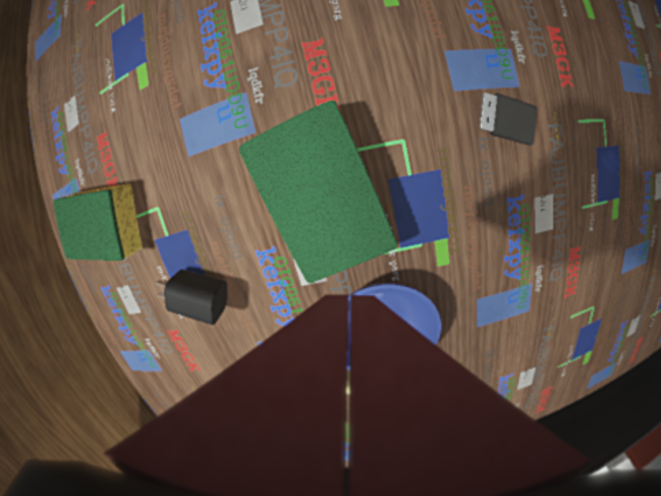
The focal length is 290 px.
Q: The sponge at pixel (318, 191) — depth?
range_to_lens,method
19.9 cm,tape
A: The camera is 19.9 cm from the sponge at pixel (318, 191).
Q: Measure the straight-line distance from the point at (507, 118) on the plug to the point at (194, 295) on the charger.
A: It comes to 30.4 cm.
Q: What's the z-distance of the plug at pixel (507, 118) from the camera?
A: The camera is 19 cm from the plug at pixel (507, 118).
